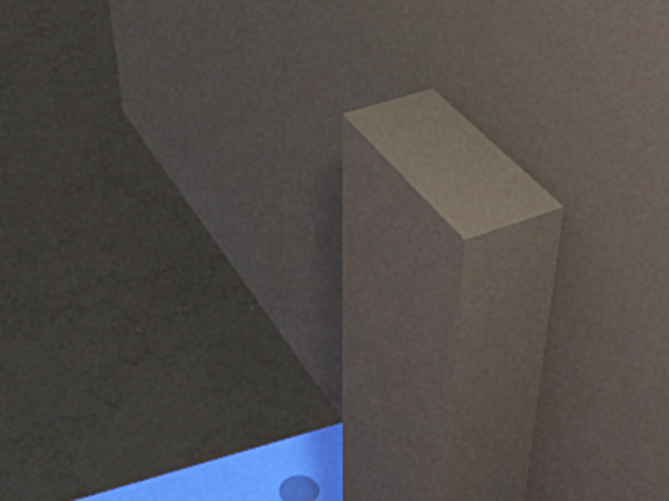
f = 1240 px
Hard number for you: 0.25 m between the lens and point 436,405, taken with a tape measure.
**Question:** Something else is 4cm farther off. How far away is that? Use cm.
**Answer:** 29cm

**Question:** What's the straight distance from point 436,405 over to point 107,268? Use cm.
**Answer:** 125.9cm

